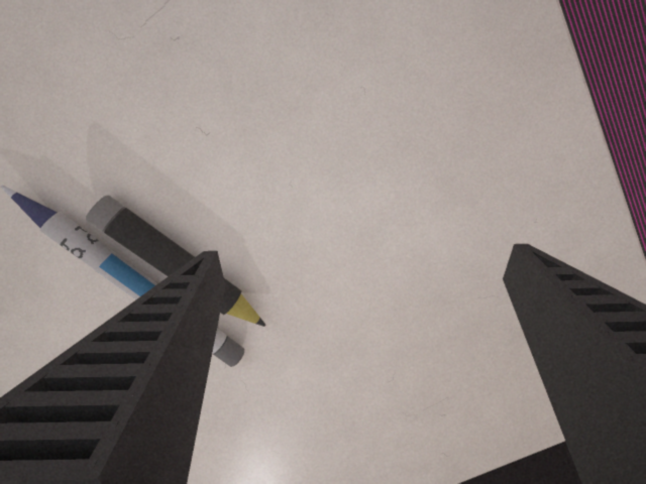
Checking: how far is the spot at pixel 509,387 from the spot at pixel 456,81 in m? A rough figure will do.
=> 0.2
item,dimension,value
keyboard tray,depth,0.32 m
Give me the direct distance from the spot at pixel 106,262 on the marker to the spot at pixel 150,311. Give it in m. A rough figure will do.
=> 0.14
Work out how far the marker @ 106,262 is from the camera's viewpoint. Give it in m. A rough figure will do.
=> 0.21
